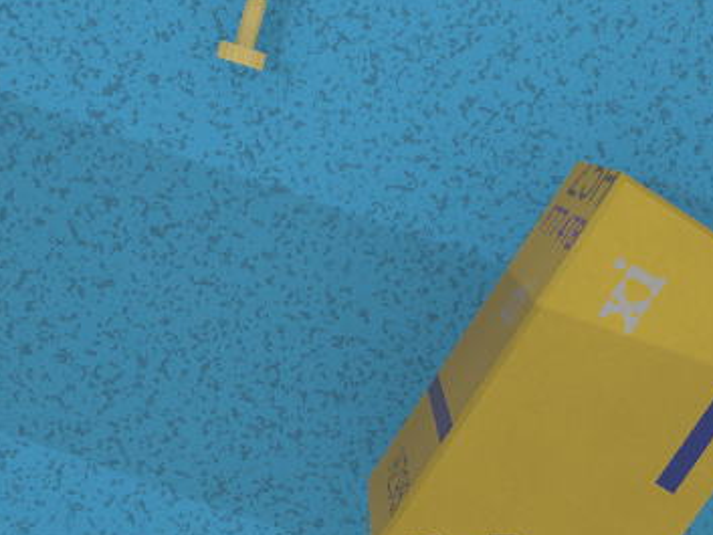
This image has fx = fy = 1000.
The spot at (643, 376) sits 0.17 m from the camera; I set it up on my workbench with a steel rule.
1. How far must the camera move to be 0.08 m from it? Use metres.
0.09 m
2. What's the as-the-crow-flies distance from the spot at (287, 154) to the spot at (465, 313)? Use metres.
About 0.05 m
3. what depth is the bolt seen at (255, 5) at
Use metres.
About 0.19 m
